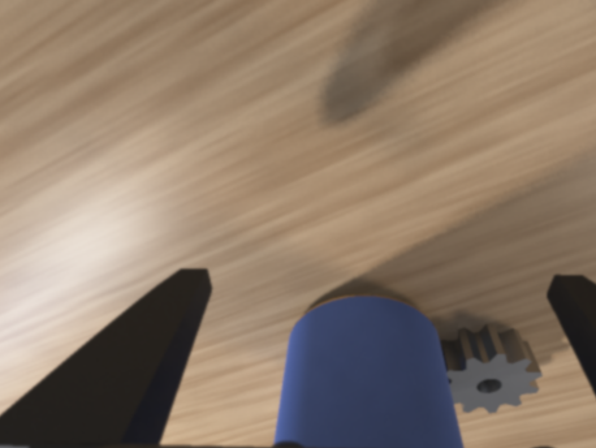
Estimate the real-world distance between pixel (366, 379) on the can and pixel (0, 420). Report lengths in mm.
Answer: 91 millimetres
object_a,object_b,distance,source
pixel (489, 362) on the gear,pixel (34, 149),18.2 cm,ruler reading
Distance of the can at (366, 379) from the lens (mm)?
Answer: 127 millimetres
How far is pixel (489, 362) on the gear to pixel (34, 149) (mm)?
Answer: 182 millimetres
